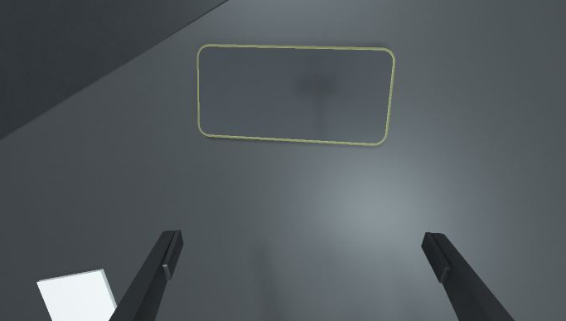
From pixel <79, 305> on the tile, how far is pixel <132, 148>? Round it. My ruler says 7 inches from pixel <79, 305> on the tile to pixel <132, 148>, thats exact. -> 7 inches
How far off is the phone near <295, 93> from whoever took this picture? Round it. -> 10 inches
